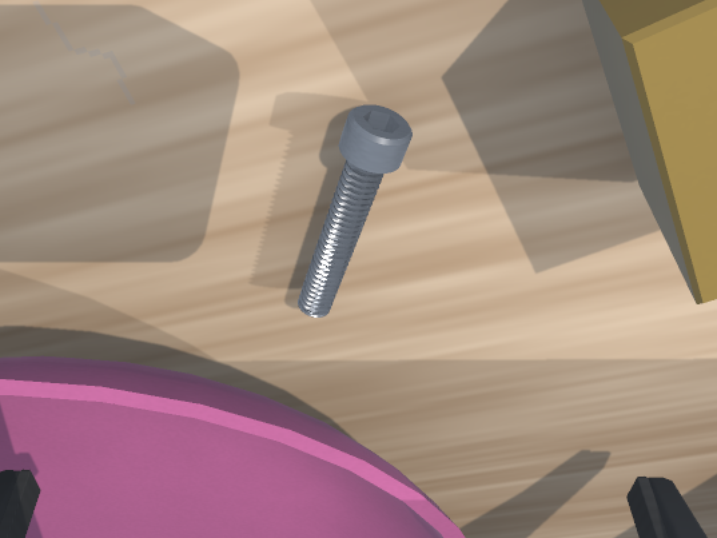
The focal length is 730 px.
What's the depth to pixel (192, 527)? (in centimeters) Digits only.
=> 14.9
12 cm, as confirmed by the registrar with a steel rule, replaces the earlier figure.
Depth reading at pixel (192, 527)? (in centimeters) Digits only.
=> 12
